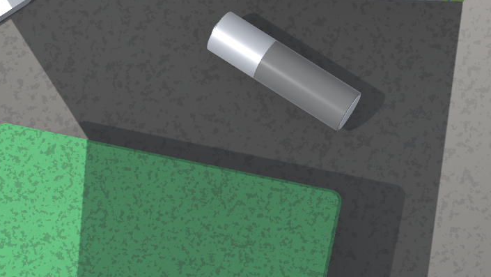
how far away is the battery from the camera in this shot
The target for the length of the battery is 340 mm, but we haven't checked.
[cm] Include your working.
Real size ≈ 5.1 cm
Edges: (213, 27), (351, 113)
Size in pixels = √((351 - 213)² + (113 - 27)²) = 163 px
Focal length ≈ 1290 px
Depth = focal length × real size / size in pixels = 1290 × 5.1 / 163 = 40.4 cm
